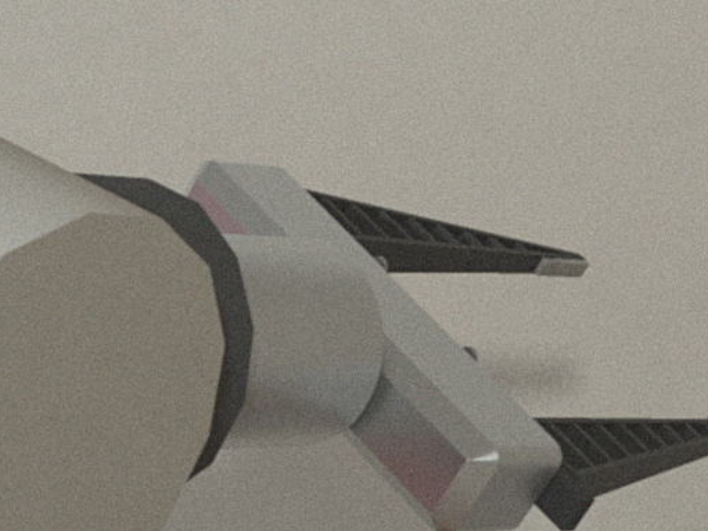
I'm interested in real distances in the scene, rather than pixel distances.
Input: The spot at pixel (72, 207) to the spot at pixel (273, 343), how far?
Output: ~106 mm.
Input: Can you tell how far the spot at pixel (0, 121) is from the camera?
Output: ~923 mm.
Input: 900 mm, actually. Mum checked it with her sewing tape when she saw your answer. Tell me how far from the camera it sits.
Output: 900 mm.
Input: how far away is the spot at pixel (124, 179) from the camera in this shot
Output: ~585 mm.
